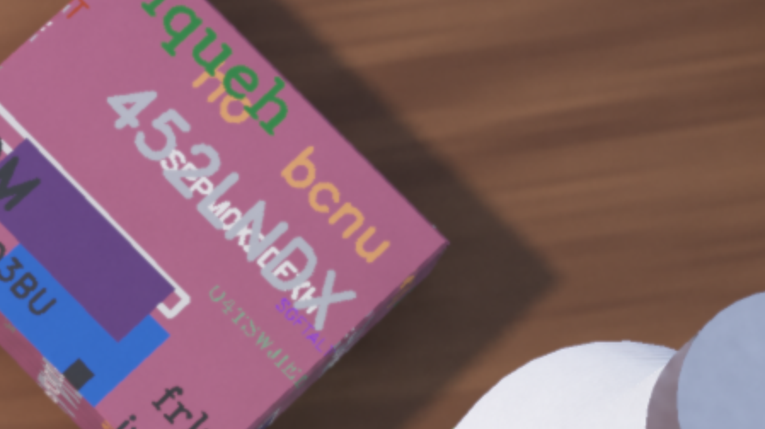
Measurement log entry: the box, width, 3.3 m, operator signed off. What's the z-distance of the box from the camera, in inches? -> 24.7 in
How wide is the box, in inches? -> That 3.3 m doesn't fit this picture. I'd estimate 3.3 in.
